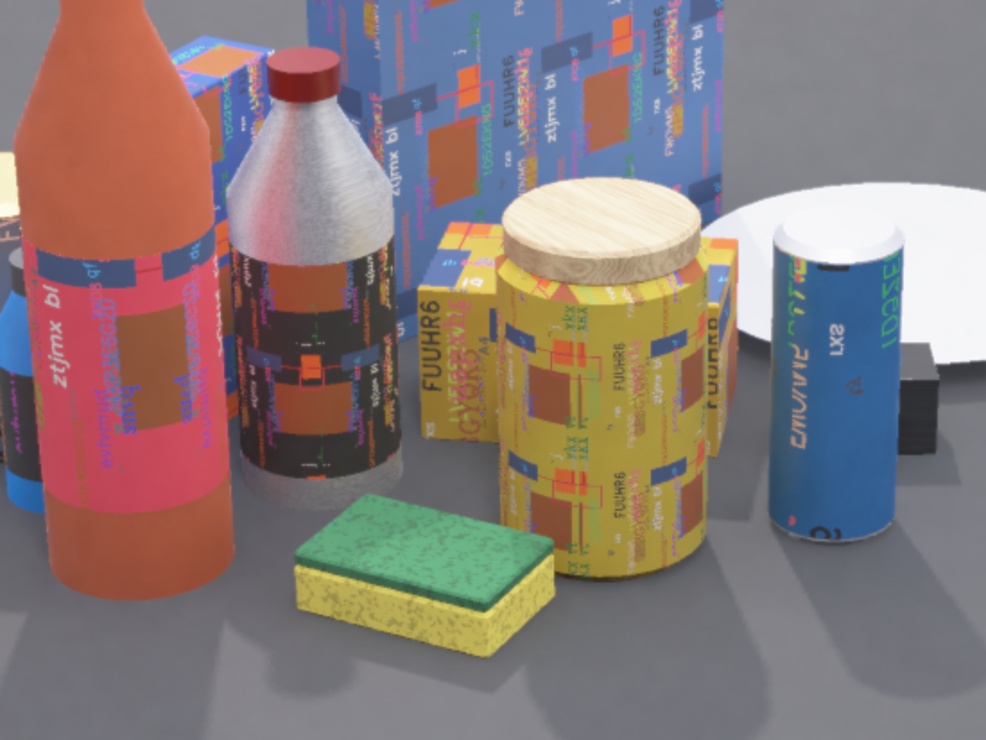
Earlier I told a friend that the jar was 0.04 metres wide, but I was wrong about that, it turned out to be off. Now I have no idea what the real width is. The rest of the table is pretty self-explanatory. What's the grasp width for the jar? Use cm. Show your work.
Distance from the camera ≈ 135.4 cm
Edge pixels: (497, 379), (707, 379)
Span in pixels = 707 - 497 = 210 px
Focal length ≈ 3380 px
Actual span = distance from the camera · span in pixels / focal length = 135.4 · 210 / 3380 = 8.4 cm
